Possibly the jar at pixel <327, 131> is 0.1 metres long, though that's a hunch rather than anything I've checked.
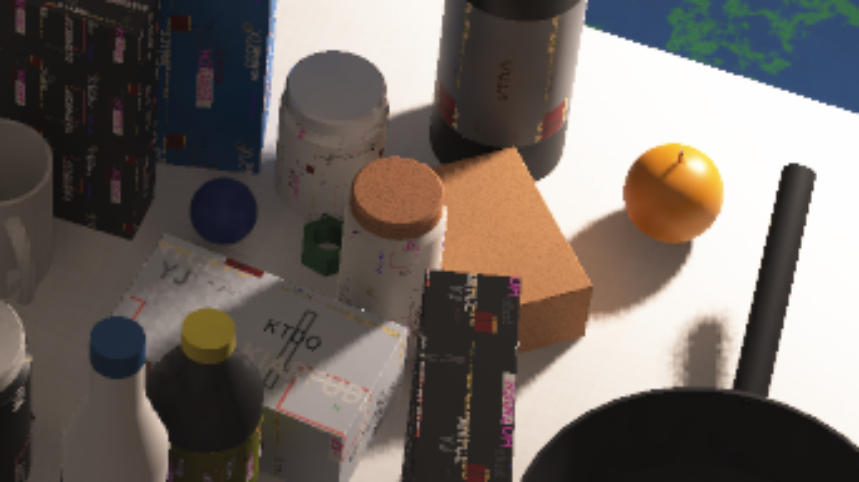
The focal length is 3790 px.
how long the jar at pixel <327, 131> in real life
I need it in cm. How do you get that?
Distance ≈ 237.4 cm
Endpoints: (325, 218), (338, 50)
Apparent span = √((338 − 325)² + (218 − 50)²) = 169 px
True span = distance × apparent span / focal length = 237.4 × 169 / 3790 = 10.6 cm
